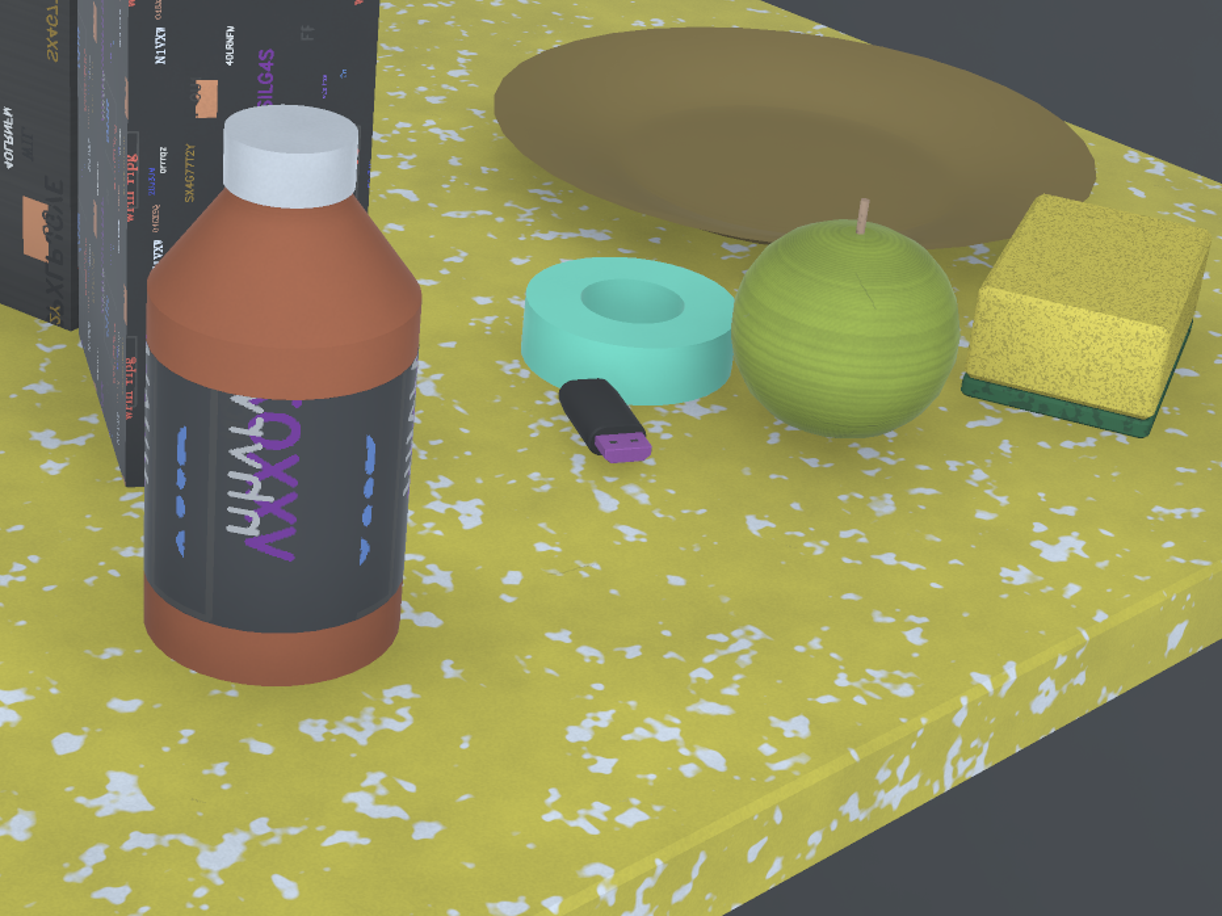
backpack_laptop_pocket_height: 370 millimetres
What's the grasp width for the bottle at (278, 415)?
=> 62 millimetres or so.
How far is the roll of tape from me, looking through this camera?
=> The depth is 737 millimetres.
